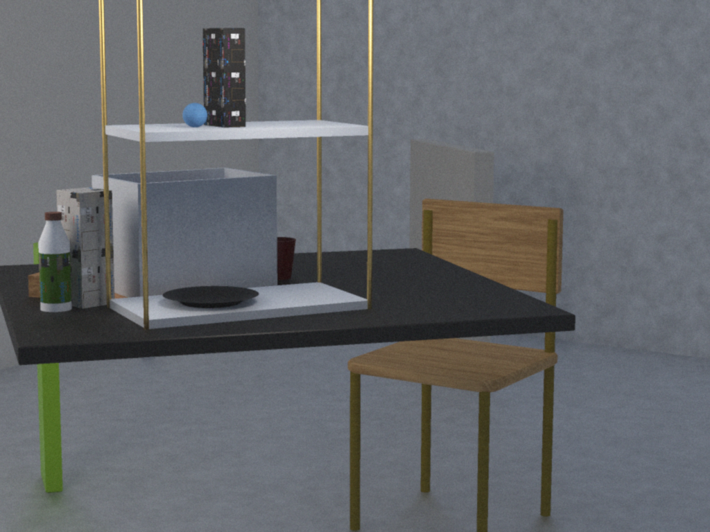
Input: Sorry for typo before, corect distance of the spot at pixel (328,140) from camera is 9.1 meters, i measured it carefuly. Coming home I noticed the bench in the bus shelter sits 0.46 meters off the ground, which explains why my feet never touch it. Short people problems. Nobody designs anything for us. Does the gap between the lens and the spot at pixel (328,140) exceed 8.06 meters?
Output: yes
